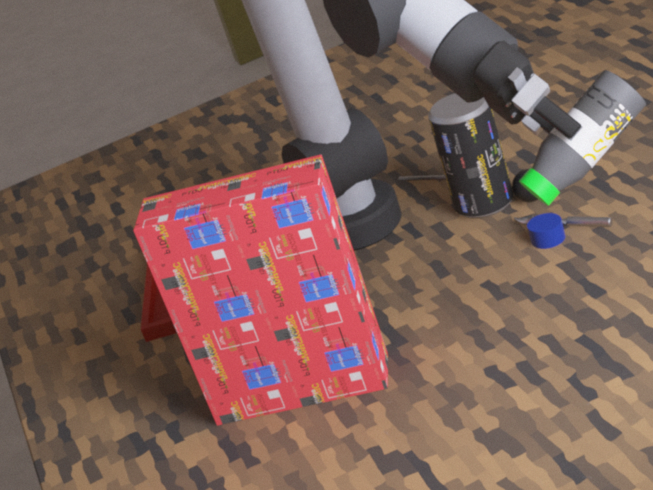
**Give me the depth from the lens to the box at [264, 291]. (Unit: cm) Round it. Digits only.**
115

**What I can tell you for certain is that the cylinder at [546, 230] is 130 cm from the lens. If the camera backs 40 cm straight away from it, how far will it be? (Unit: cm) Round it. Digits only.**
170

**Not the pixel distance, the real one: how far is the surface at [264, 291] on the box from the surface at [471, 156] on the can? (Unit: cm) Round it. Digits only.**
32

